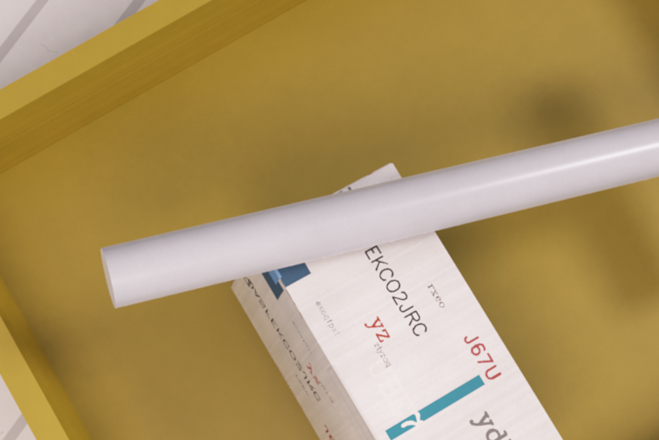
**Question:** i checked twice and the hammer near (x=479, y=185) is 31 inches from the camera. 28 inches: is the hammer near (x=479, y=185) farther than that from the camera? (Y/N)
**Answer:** Y

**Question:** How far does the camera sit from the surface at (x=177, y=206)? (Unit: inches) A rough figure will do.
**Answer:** approximately 37 inches

